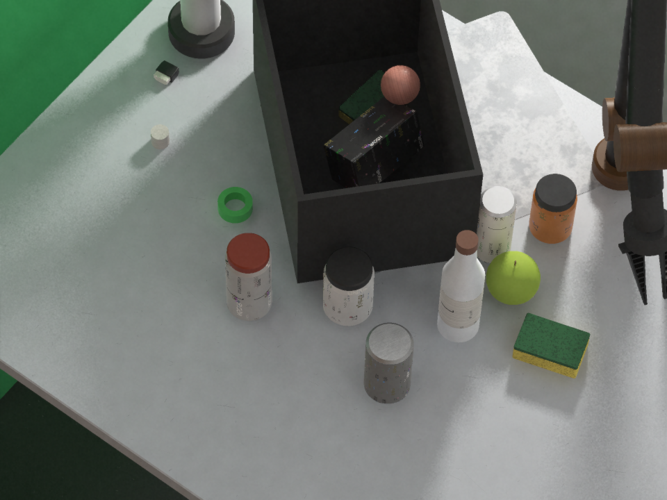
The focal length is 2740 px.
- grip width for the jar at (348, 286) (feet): 0.2
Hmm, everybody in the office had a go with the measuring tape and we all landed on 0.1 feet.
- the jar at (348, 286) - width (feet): 0.1
